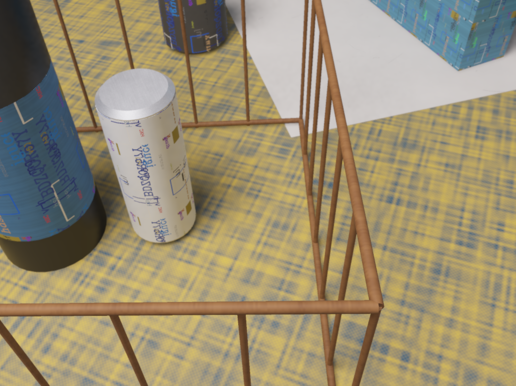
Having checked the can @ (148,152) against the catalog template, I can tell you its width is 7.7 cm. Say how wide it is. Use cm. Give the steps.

Physical size: about 7.7 cm (your figure)
So the width is 7.7 cm.
